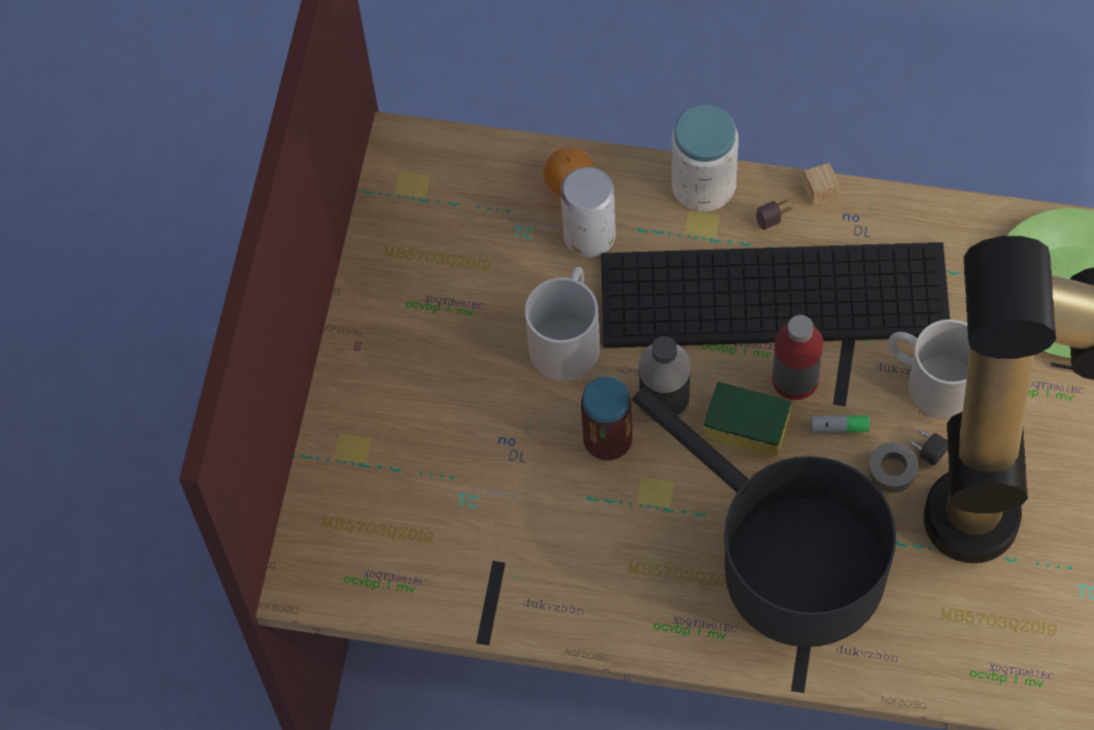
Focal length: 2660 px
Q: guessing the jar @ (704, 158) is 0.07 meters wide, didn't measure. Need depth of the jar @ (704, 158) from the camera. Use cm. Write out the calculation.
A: Physical size ≈ 8.1 cm
Edge pixels: (672, 157), (737, 157)
Size in the image = 737 − 672 = 65 px
Depth = focal length × physical size / size in the image = 2660 × 8.1 / 65 = 331.5 cm
